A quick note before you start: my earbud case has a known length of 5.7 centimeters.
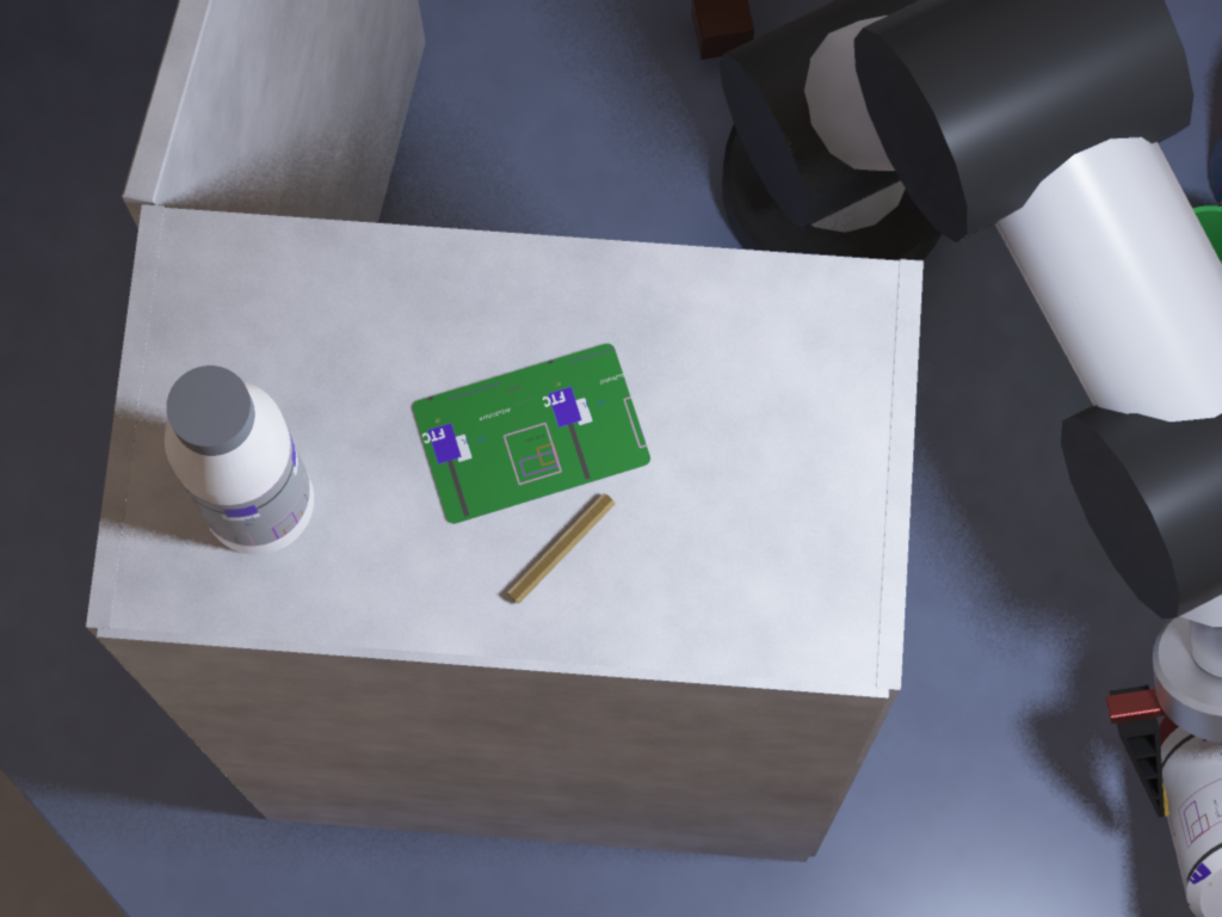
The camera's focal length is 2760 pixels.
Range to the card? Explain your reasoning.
Physical size ≈ 8.6 cm
Endpoints: (429, 464), (631, 402)
Size in pixels = √((631 − 429)² + (464 − 402)²) = 211 px
Distance from the camera = focal length × physical size ÷ size in pixels = 2760 × 8.6 ÷ 211 = 112.5 cm
